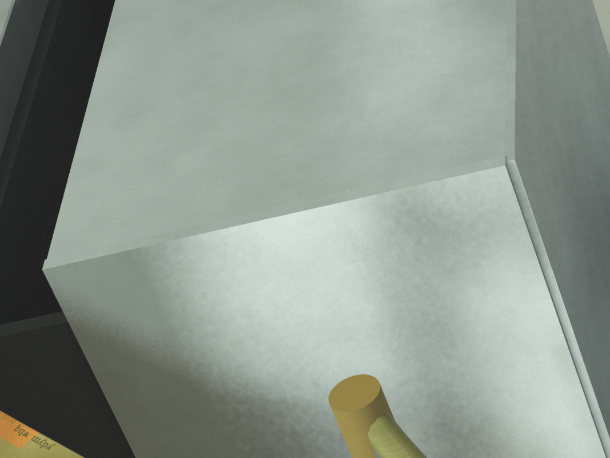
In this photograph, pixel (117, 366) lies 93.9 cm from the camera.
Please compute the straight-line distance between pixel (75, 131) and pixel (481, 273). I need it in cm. The 3D distance between pixel (75, 131) and pixel (481, 273) comes to 30.7 cm.
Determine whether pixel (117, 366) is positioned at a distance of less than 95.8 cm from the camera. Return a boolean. True
